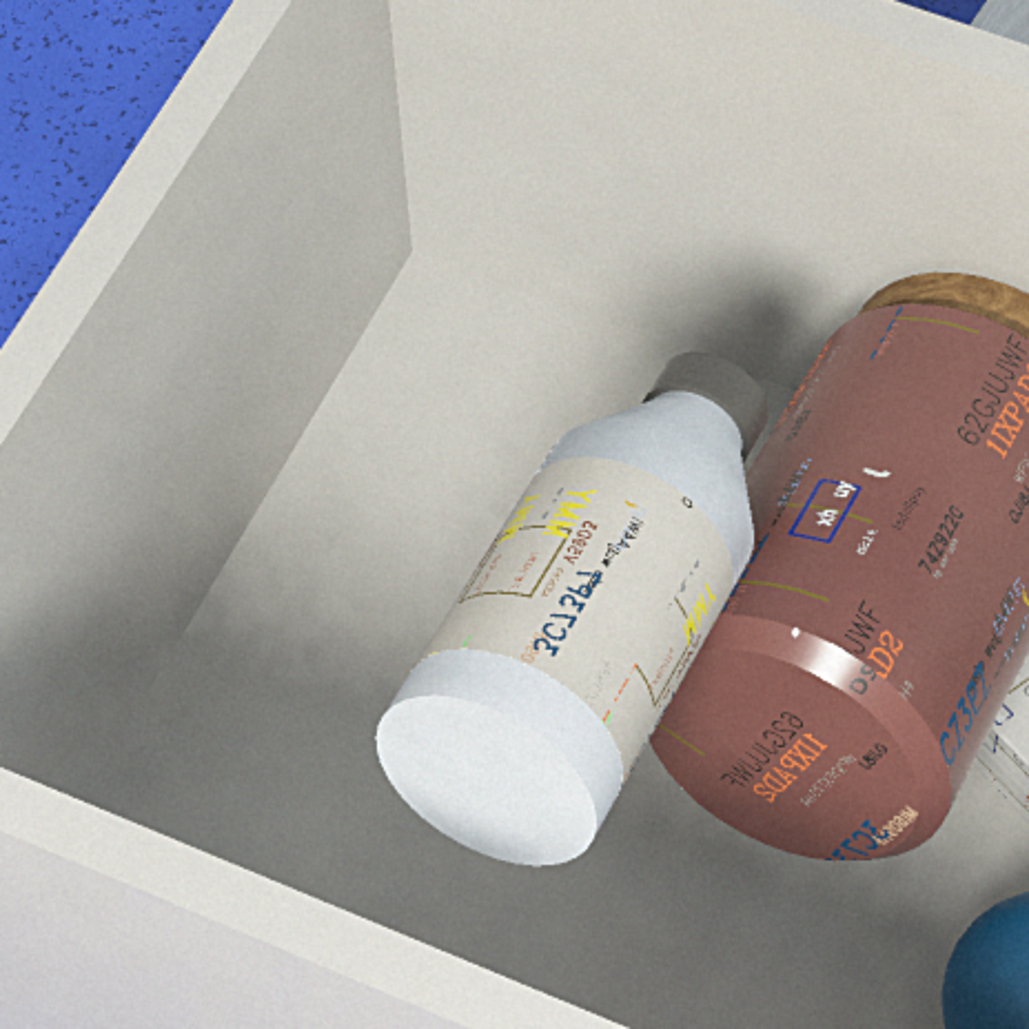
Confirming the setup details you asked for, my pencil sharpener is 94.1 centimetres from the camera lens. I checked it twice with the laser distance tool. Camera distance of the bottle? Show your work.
Actual size ~ 5.5 cm
Endpoints: (493, 541), (691, 660)
Apparent size = sqrt((691 - 493)**2 + (660 - 541)**2) = 231 px
Focal length ~ 3390 px
Depth = focal length * actual size / apparent size = 3390 * 5.5 / 231 = 80.7 cm
